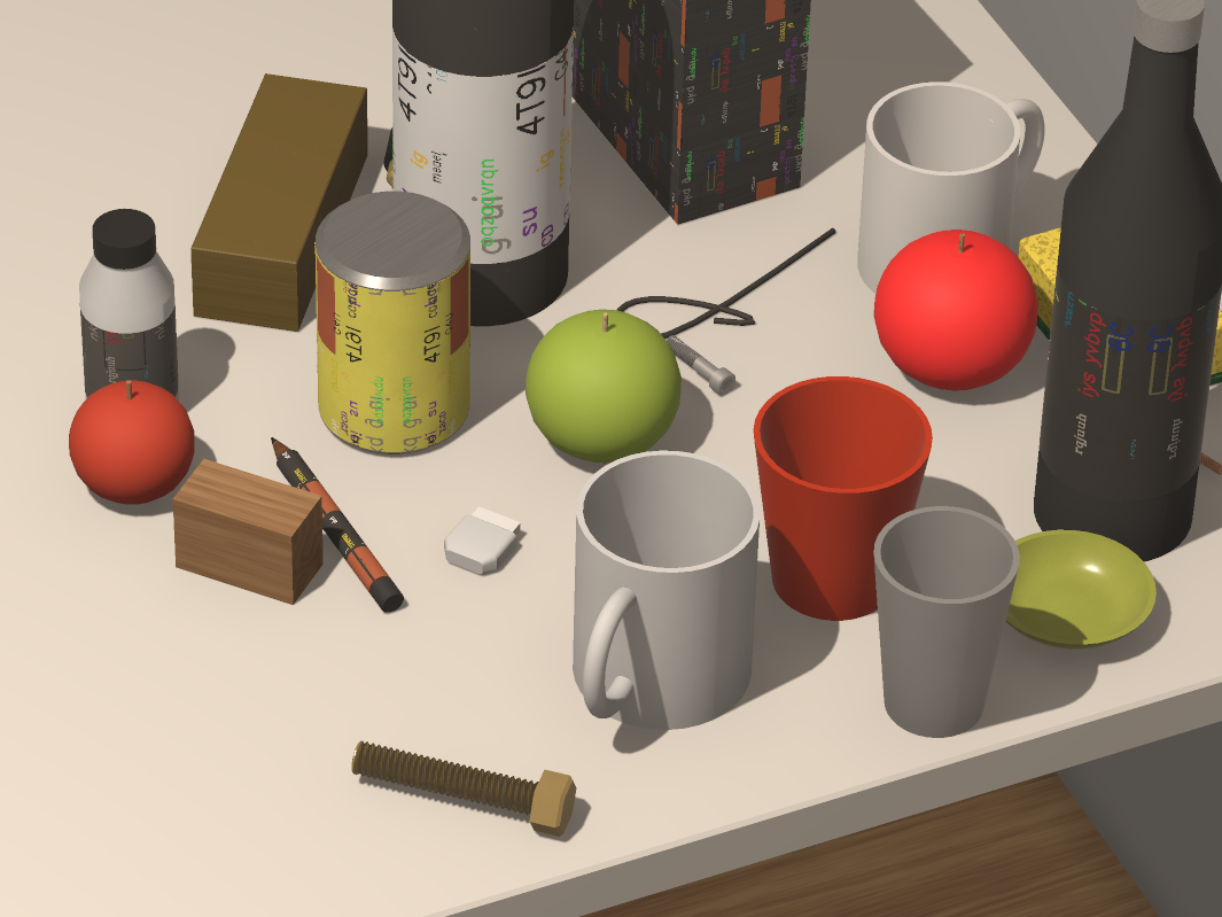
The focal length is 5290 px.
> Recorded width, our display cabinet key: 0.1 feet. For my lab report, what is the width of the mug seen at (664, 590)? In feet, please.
0.3 feet
